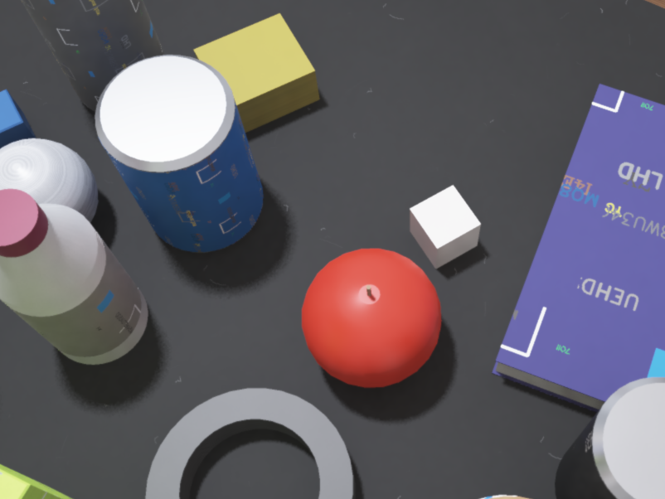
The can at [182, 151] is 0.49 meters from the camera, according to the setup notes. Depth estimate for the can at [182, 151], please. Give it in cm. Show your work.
Distance from the camera = 49.0 cm (from the question)
So the depth is 49.0 cm.
